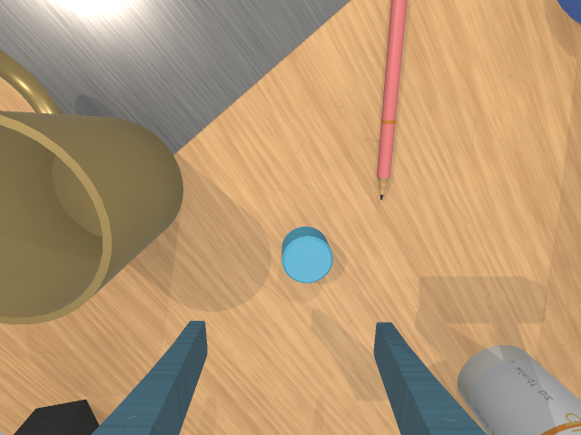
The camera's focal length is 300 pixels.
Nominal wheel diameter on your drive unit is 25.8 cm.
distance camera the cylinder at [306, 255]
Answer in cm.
Somewhere near 17.5 cm.
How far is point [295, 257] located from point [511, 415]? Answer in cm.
approx 16.5 cm
